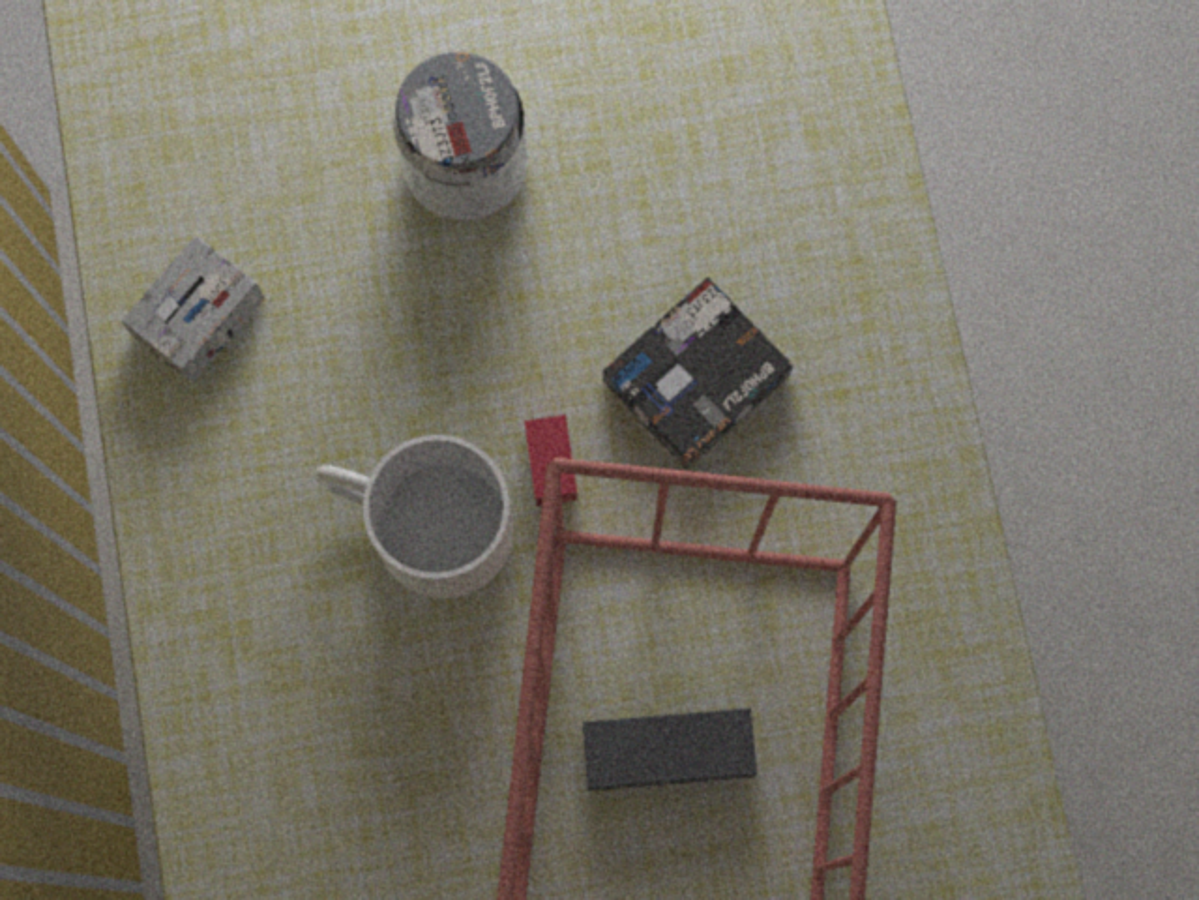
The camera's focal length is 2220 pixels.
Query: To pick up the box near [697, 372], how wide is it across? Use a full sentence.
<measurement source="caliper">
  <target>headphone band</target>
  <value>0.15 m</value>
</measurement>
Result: Edge to edge, the box near [697, 372] spans 0.09 m.
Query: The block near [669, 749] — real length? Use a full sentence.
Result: The true length of the block near [669, 749], not its pixel size, is 0.1 m.
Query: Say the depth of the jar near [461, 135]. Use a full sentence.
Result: The camera sees the jar near [461, 135] at a depth of 1.31 m.
